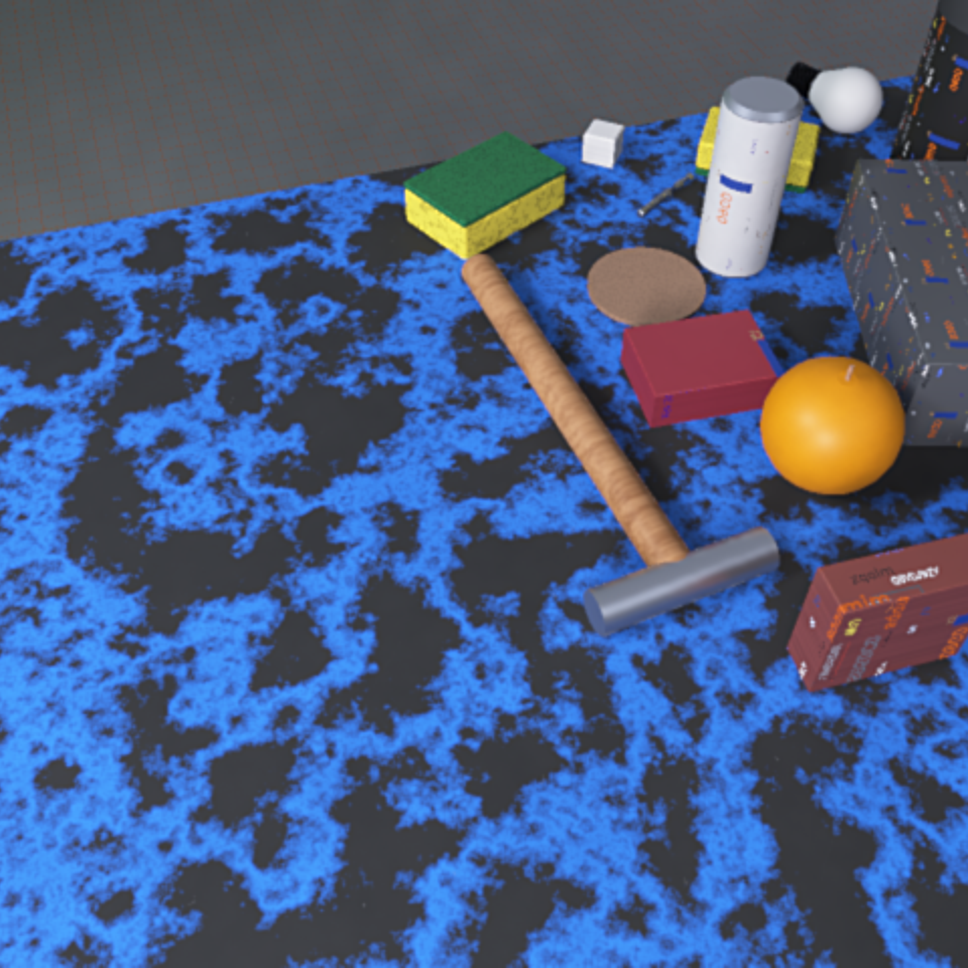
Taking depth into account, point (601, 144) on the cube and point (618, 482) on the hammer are 14.1 inches apart.
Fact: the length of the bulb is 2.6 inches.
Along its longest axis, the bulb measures 2.6 inches.
